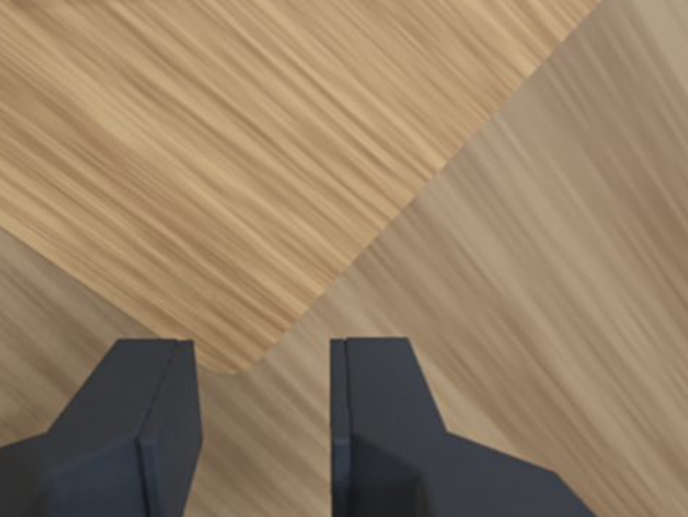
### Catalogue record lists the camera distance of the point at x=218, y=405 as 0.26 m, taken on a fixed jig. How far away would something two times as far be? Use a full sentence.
That would be 0.52 m.

